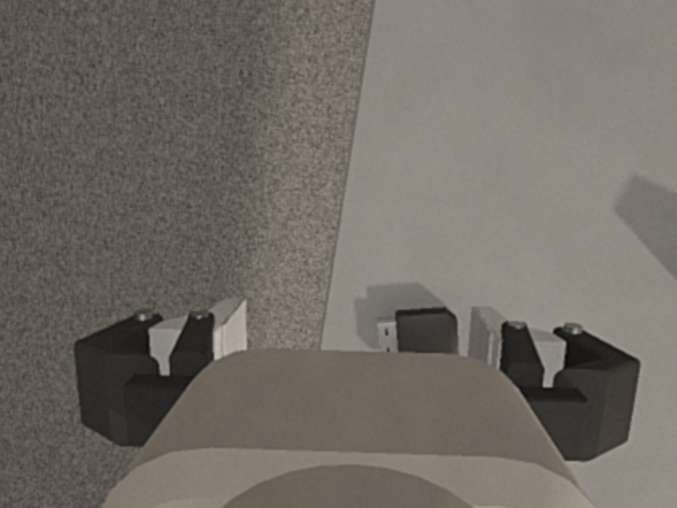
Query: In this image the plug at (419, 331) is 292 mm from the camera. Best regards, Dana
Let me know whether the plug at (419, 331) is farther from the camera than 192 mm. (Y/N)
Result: Y
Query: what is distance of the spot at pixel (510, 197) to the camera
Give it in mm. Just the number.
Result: 278
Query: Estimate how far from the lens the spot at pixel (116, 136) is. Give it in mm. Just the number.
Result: 1147
